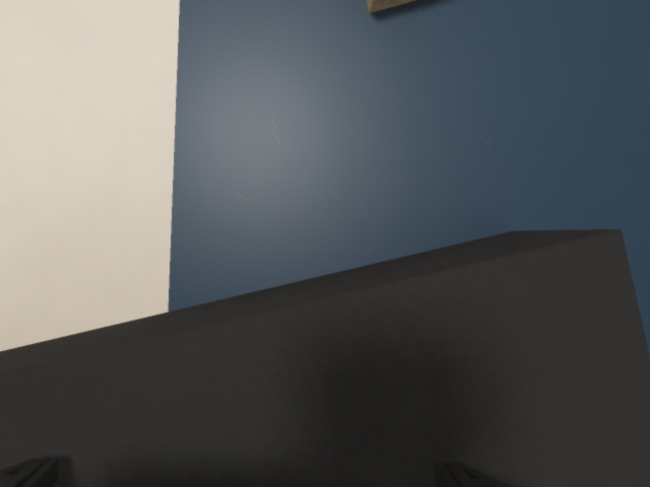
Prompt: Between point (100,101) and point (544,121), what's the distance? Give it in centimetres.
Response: 18.6cm

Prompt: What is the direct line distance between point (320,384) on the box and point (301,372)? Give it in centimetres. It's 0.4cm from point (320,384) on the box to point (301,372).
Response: 0.4cm

